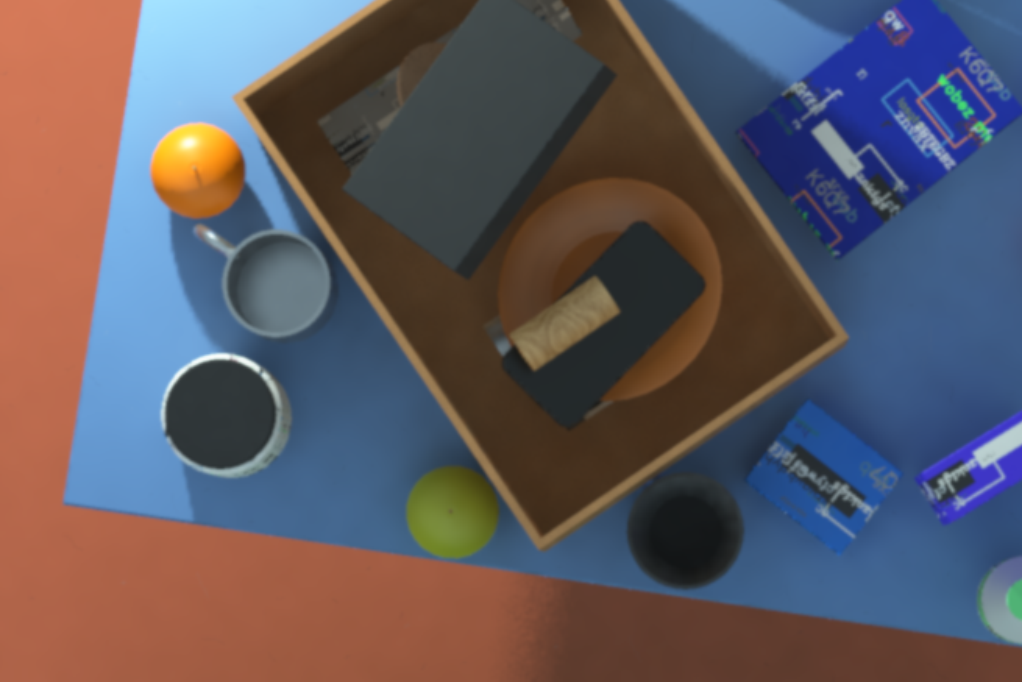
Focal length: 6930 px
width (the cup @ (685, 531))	8 cm.
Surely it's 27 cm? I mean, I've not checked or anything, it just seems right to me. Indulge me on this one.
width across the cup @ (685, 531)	8 cm.
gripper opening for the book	12 cm.
